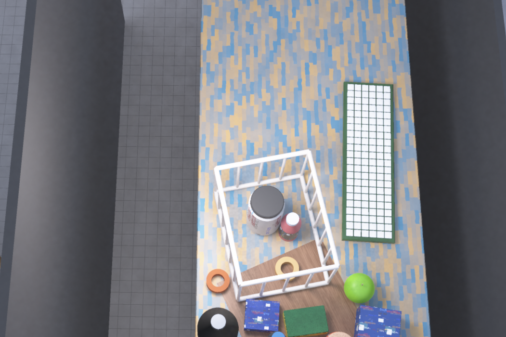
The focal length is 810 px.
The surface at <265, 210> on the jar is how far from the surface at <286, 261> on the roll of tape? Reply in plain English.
I'd say 0.17 metres.
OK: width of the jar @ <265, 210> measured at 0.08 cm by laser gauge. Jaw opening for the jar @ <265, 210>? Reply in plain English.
Roughly 0.08 metres. The 0.08 cm figure must have the wrong number or unit.
